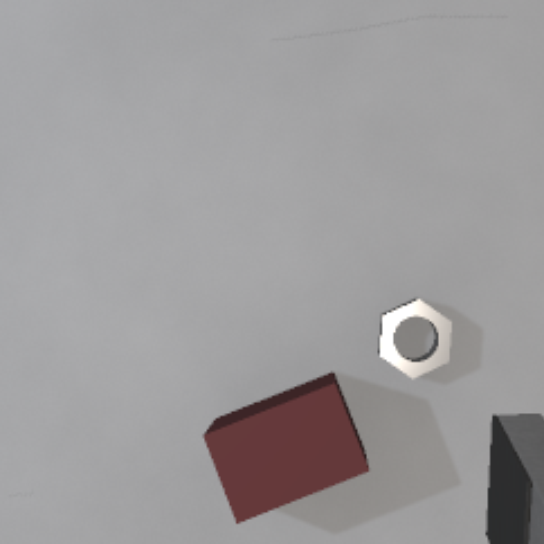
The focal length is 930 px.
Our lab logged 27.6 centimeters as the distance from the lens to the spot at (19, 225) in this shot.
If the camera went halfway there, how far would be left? 13.8 centimeters.
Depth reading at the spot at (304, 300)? 27.1 centimeters.
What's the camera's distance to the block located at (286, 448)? 24.4 centimeters.
